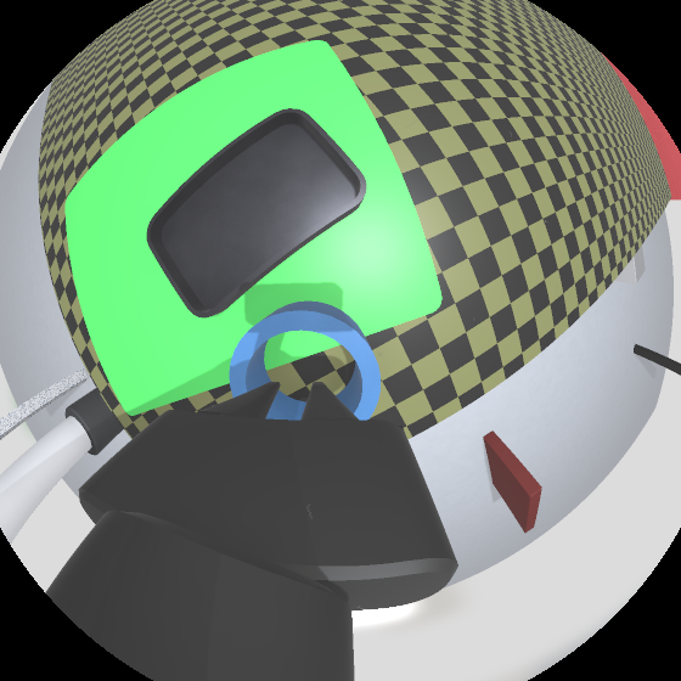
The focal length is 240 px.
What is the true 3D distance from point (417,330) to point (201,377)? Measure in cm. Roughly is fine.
20 cm.
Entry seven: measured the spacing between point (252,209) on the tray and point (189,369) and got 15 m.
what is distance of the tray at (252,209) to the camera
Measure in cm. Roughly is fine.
16 cm.
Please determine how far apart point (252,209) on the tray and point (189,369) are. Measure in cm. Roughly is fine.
Roughly 15 cm. The 15 m figure must have the wrong number or unit.
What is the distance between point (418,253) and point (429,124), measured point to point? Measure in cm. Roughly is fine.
13 cm.
